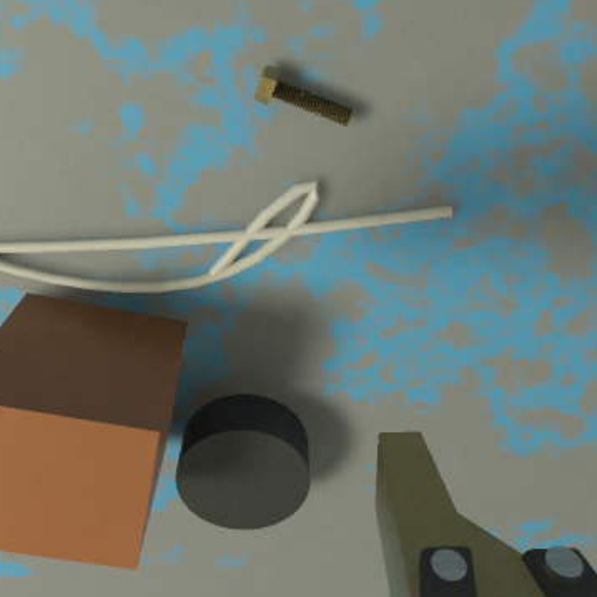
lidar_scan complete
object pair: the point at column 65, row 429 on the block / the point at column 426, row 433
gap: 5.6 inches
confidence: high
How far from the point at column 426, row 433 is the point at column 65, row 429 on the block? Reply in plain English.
That's given as 5.6 inches.
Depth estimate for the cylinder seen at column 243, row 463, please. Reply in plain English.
The depth is 8.8 inches.
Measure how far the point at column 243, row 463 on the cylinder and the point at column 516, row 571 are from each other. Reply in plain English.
5.9 inches
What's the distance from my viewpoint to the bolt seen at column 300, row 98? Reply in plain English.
The depth is 6.8 inches.
